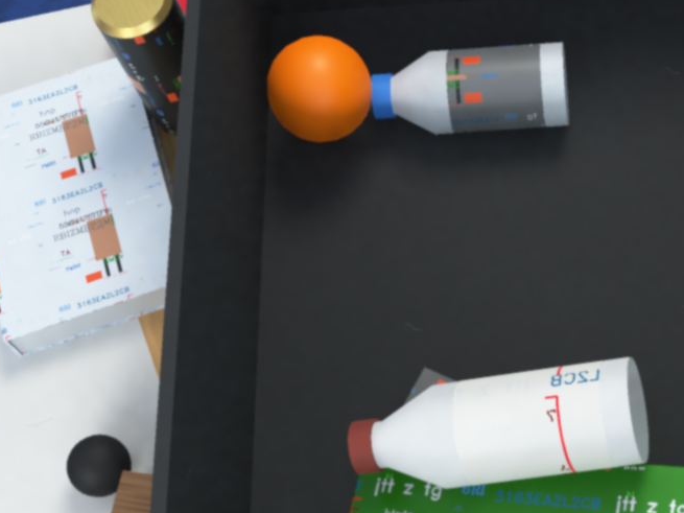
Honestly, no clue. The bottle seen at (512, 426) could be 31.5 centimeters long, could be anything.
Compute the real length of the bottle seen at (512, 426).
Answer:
16.5 centimeters
